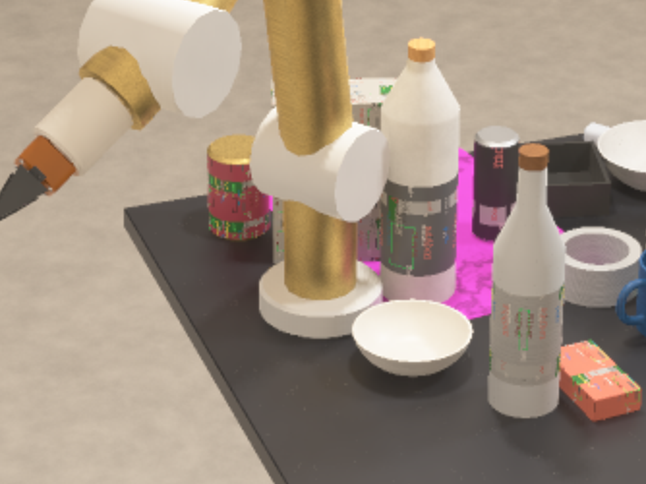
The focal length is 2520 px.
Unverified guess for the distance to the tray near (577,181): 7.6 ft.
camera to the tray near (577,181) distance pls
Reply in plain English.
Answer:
10.4 ft or so.
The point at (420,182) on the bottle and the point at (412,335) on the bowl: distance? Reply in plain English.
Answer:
~0.6 ft
